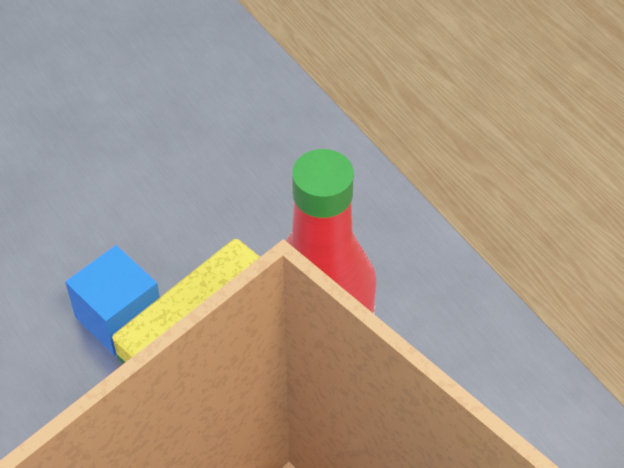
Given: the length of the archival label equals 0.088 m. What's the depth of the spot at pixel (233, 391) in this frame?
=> The depth is 0.645 m.
